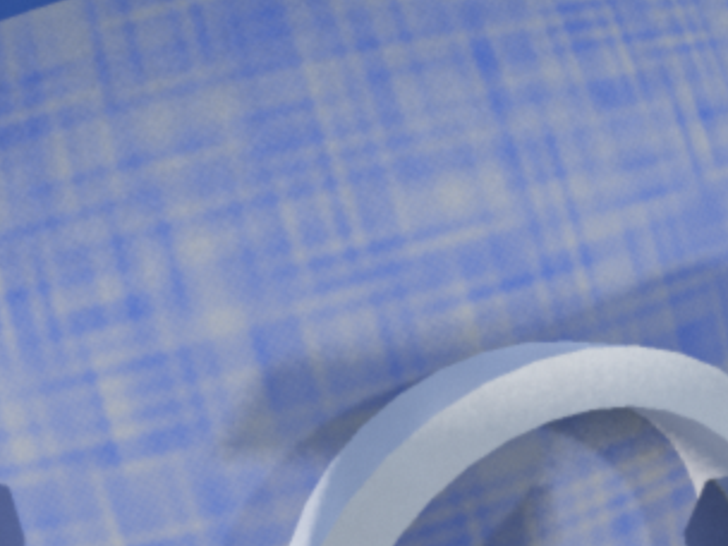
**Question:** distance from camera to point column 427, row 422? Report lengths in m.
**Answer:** approximately 0.09 m

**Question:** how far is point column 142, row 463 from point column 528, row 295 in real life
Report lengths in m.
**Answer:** approximately 0.07 m

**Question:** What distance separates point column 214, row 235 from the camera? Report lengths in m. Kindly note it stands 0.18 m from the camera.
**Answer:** 0.18 m

